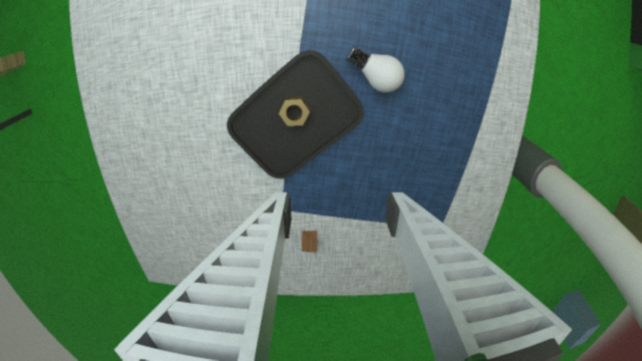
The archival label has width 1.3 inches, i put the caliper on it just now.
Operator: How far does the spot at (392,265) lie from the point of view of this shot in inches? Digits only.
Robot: 22.7
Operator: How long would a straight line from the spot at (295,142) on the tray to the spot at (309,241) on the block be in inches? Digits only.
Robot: 7.1
